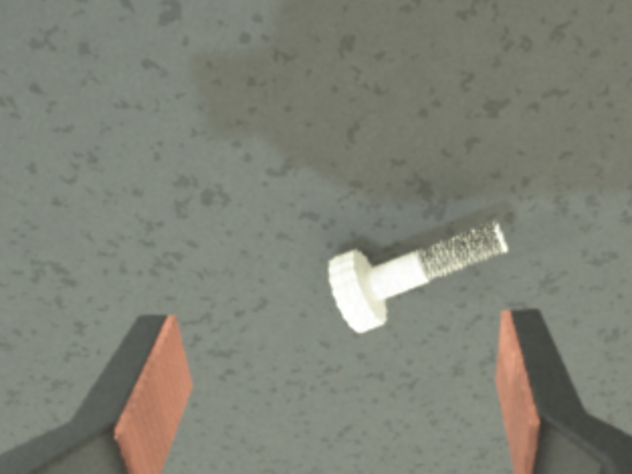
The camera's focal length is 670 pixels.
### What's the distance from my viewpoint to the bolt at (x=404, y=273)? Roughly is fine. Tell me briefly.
Approximately 0.19 m.

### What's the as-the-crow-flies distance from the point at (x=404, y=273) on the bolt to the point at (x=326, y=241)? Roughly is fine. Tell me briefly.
Straight line: 0.03 m.

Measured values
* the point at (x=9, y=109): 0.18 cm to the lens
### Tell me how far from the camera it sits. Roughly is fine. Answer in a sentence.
I think there's been a mix-up: it looks like 0.18 m, not 0.18 cm.

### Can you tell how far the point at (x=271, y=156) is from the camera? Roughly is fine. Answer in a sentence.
It's roughly 0.19 m from the lens.

